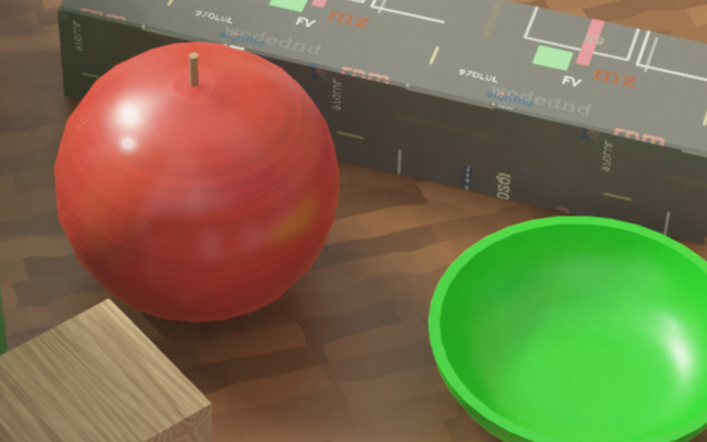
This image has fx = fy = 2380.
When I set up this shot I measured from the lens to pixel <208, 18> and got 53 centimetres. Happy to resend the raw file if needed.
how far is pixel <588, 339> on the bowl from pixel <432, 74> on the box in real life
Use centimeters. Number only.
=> 6.9
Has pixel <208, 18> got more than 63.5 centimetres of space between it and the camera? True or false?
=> false
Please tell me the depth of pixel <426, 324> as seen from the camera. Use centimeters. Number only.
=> 50.3
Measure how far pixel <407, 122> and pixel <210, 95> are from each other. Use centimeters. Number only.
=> 6.5
